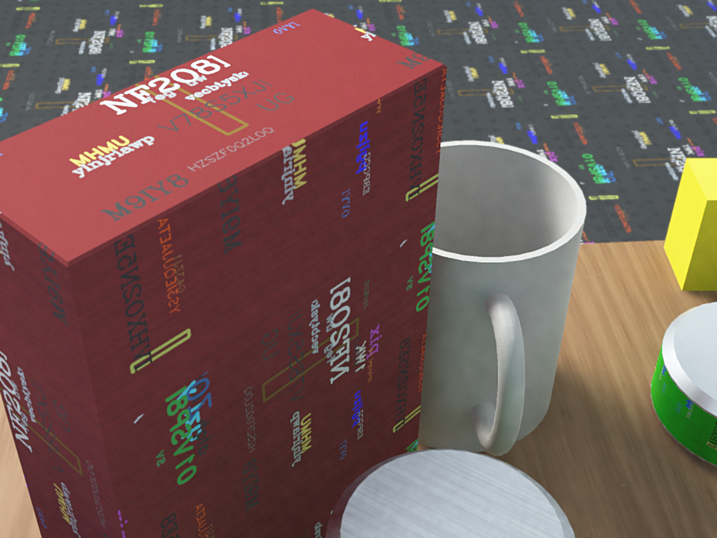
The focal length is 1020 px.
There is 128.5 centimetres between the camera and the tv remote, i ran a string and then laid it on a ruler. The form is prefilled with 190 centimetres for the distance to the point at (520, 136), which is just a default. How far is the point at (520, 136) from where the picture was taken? approximately 247.9 centimetres
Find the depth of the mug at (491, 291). approximately 39 centimetres
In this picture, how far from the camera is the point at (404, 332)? approximately 37.3 centimetres
